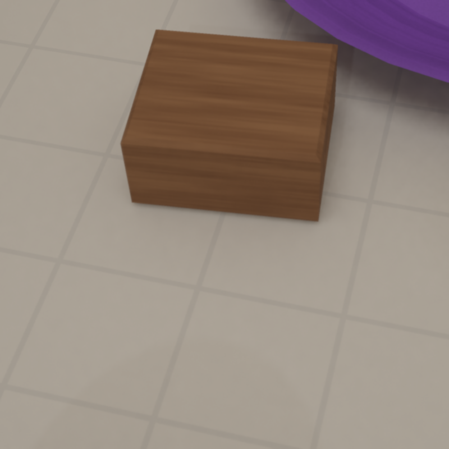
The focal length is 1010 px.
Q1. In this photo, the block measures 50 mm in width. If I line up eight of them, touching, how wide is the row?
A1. 400 mm

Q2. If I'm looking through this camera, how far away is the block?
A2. 245 mm

